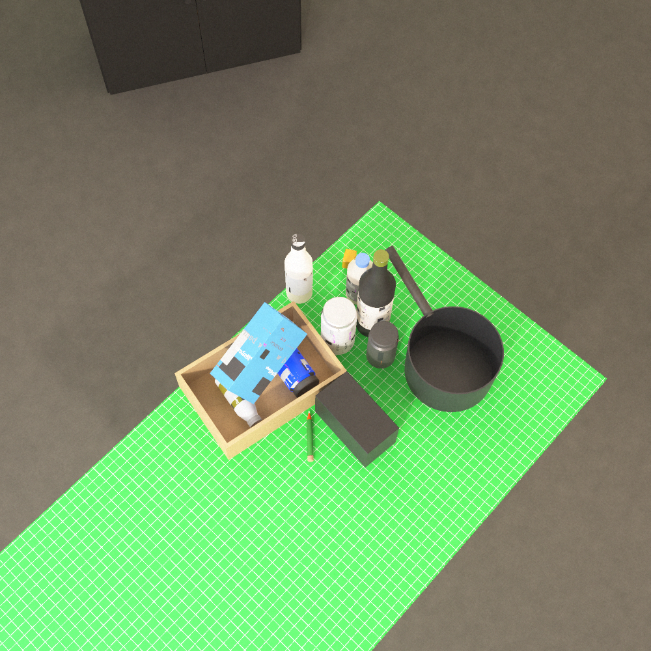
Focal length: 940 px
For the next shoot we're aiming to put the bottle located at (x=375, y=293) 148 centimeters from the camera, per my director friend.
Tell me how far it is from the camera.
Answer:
190 centimeters
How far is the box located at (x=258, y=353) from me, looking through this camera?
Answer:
186 centimeters
